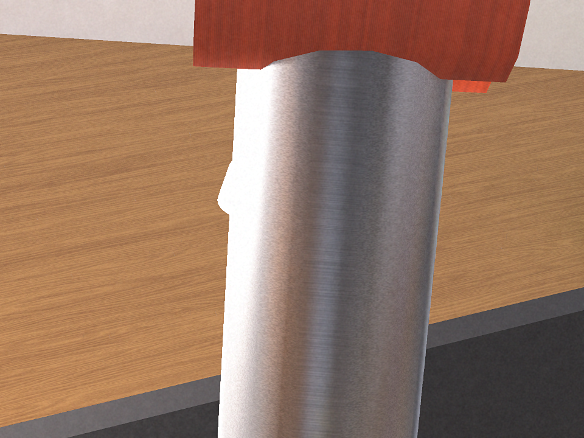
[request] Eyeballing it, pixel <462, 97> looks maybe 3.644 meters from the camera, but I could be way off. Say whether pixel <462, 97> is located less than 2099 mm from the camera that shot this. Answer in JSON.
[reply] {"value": false}
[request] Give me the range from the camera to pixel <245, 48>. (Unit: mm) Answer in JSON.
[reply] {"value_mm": 612}
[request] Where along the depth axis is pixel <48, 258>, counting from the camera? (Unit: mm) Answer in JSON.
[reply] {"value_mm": 2727}
